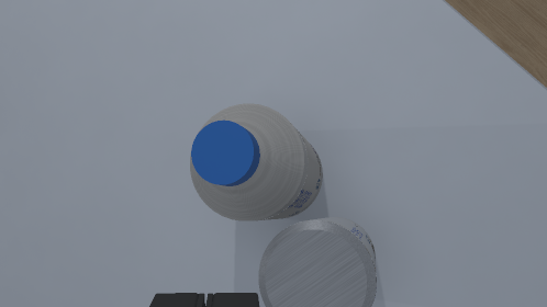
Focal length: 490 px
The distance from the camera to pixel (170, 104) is 38.7 cm.
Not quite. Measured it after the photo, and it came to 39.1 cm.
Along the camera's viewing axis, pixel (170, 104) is 39.1 cm out.
